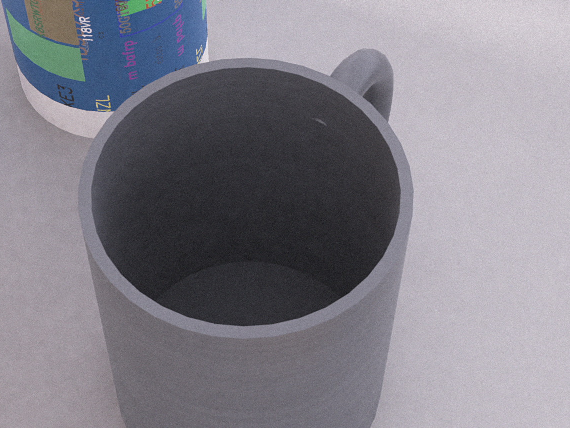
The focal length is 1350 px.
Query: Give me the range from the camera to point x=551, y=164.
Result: 0.437 metres.
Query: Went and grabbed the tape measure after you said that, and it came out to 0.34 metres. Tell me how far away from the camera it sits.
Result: 0.34 metres.
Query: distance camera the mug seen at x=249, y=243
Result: 0.313 metres.
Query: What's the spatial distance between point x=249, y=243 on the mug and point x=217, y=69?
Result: 0.065 metres.
